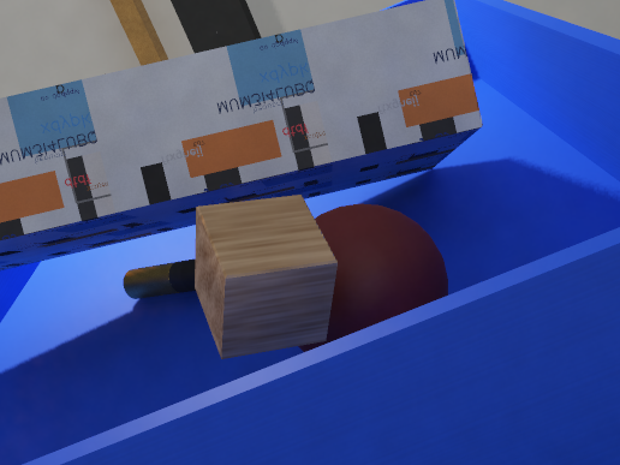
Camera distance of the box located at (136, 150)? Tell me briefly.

39.5 centimeters from the camera.

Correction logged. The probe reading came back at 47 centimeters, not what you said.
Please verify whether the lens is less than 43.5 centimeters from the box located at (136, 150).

no

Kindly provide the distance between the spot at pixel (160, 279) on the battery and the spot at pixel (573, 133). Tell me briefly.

It comes to 29.6 centimeters.

